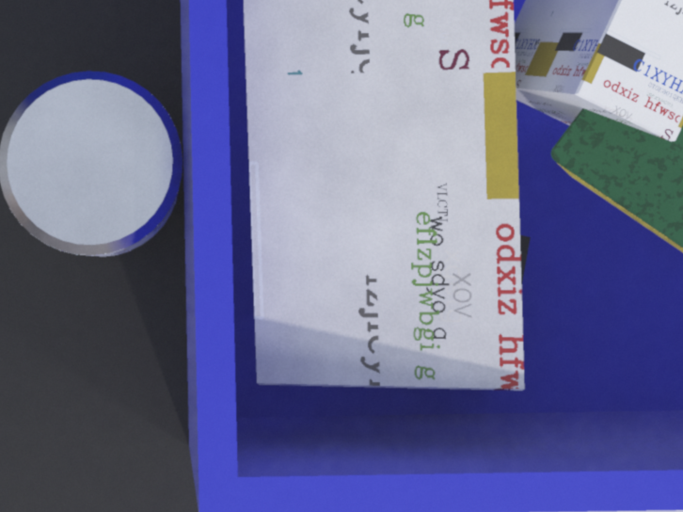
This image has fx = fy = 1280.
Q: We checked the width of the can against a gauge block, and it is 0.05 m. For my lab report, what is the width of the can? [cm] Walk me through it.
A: Actual size = 5.0 cm (from the question)
There's nothing to calculate: the width is 5.0 cm.
